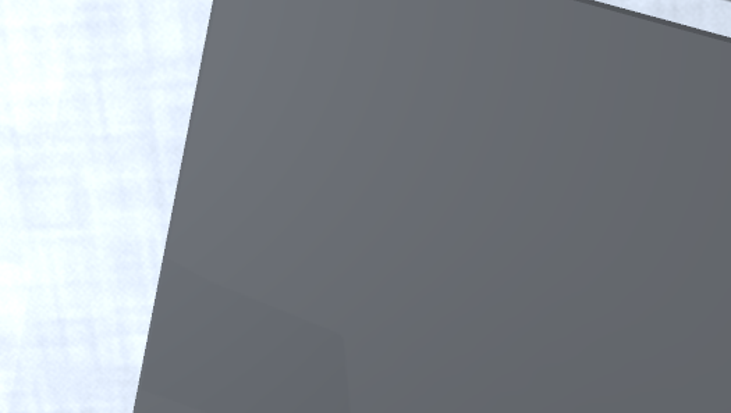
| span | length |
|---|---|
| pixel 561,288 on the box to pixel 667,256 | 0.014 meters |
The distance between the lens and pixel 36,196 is 0.138 meters.
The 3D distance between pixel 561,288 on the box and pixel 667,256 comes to 0.014 meters.
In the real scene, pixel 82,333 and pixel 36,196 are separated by 0.023 meters, point to point.
